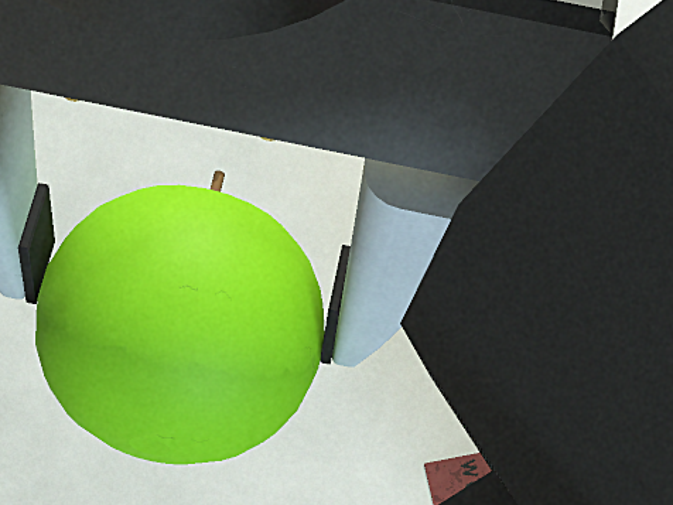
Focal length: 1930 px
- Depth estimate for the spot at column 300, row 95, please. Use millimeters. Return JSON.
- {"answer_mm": 309}
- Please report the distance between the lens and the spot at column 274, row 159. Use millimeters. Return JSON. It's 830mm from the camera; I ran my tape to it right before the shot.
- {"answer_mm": 830}
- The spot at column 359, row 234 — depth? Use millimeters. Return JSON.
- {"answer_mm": 352}
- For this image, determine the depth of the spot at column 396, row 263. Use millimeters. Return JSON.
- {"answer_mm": 356}
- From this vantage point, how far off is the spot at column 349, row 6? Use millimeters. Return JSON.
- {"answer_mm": 286}
